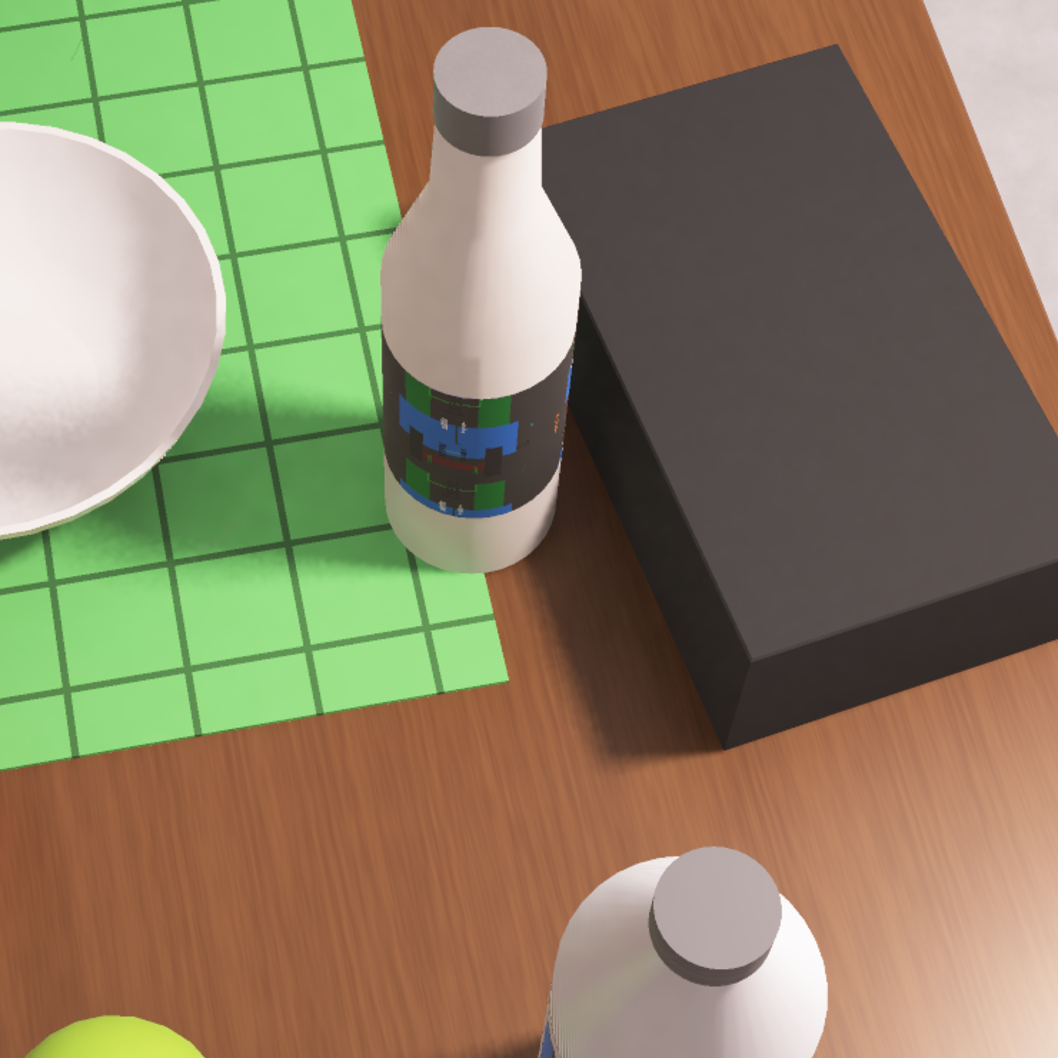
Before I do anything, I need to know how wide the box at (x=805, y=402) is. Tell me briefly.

Maybe 14.1 centimeters.

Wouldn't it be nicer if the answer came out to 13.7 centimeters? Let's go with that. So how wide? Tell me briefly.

Just about 14.1 centimeters.

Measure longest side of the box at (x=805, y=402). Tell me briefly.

Estimated 22.3 centimeters.

